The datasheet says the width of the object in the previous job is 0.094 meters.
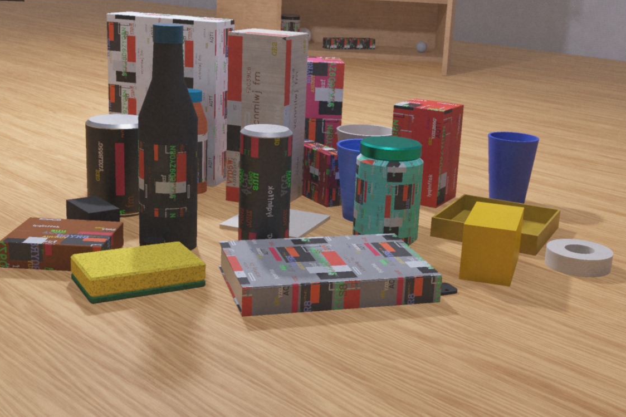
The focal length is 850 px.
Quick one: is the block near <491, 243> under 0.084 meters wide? yes
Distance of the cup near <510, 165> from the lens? 1.112 meters from the camera.
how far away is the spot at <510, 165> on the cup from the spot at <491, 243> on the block About 0.295 meters.
